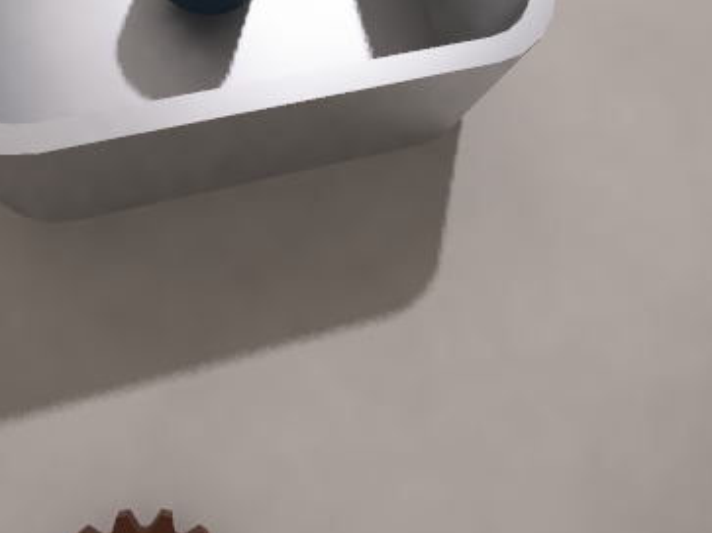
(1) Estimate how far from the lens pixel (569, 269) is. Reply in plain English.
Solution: Pixel (569, 269) is at a depth of 245 mm.
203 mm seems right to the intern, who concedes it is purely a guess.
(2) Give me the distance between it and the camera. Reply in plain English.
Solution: Seen from the camera, pixel (569, 269) lies at a depth of 245 mm.
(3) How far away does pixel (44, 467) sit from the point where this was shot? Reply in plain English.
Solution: The camera is separated from pixel (44, 467) by 191 mm.
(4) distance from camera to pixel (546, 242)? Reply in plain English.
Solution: The camera is separated from pixel (546, 242) by 245 mm.
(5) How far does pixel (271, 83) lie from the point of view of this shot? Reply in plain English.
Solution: Relative to the camera, pixel (271, 83) sits at a depth of 167 mm.
